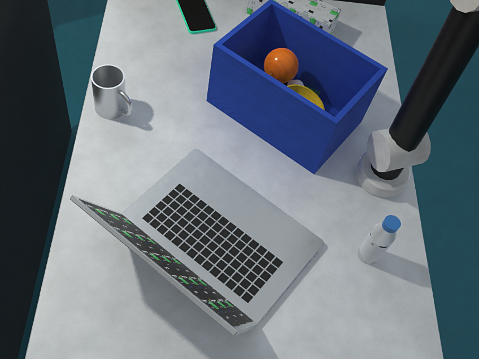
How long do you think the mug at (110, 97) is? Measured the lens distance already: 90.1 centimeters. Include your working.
Distance = 90.1 cm (as stated)
Endpoints: (103, 65), (116, 118)
Span in the image = √((116 − 103)² + (118 − 65)²) = 55 px
Focal length ≈ 560 px
Real span = distance × span in the image / focal length = 90.1 × 55 / 560 = 8.8 cm
